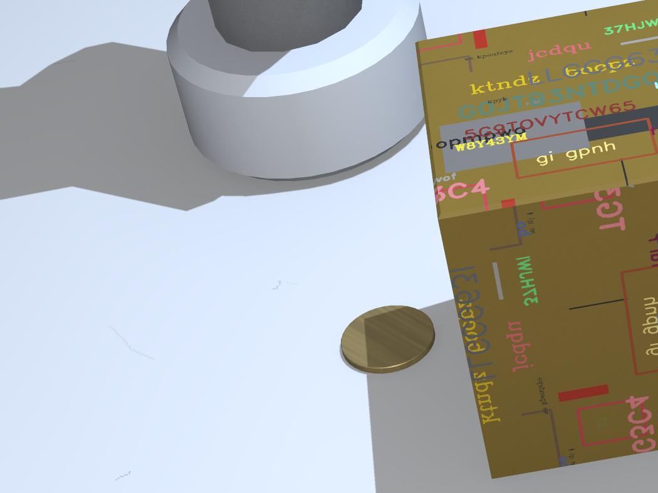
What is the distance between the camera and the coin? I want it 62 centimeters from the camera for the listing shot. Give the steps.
Actual size ≈ 2.3 cm
Opposite edges: (341, 348), (433, 330)
Size in pixels = √((433 - 341)² + (348 - 330)²) = 94 px
Focal length ≈ 2210 px
Depth = focal length × actual size / size in pixels = 2210 × 2.3 / 94 = 54.1 cm
